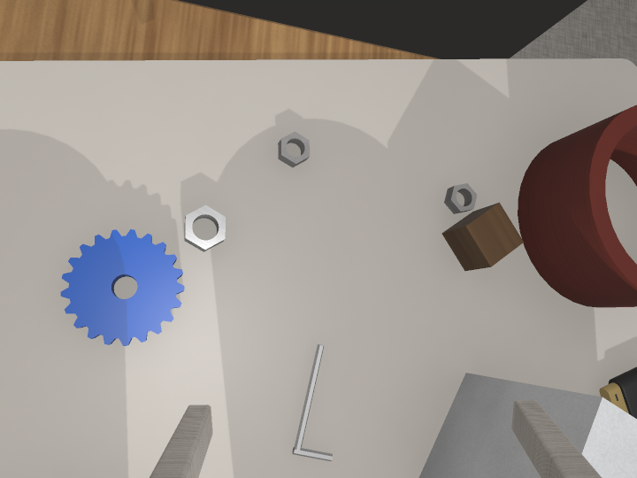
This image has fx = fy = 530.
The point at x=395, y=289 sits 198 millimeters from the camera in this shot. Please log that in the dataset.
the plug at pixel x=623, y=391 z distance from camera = 211 millimeters
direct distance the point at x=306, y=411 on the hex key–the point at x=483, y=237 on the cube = 87 millimeters
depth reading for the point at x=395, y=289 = 198 millimeters
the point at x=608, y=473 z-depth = 136 millimeters
